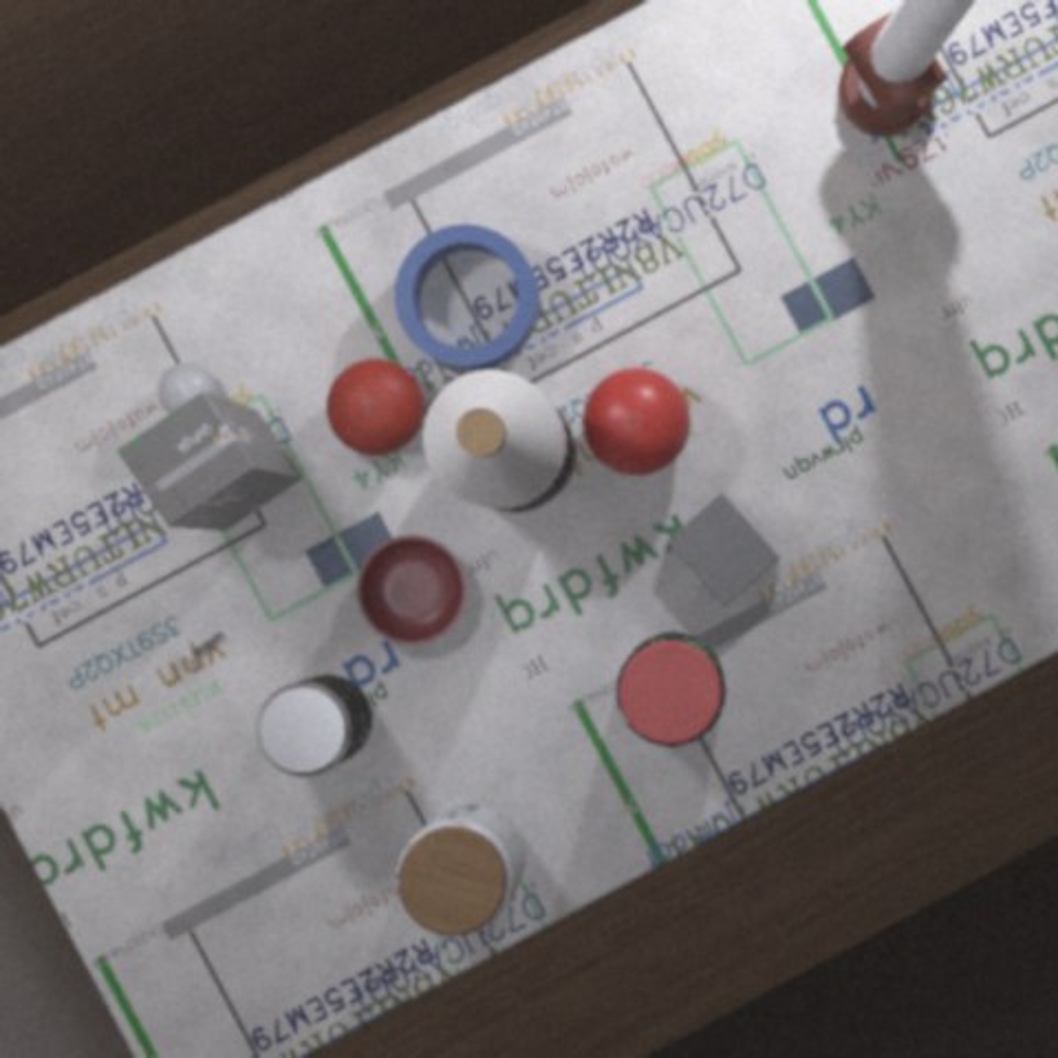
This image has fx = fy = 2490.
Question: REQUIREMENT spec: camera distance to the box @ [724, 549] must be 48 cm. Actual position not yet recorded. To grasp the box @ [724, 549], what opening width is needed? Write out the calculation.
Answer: Depth ~ 181.9 cm
Edges: (695, 518), (751, 581)
Apparent span = sqrt((751 - 695)**2 + (581 - 518)**2) = 84 px
Real span = depth * apparent span / focal length = 181.9 * 84 / 2490 = 6.1 cm
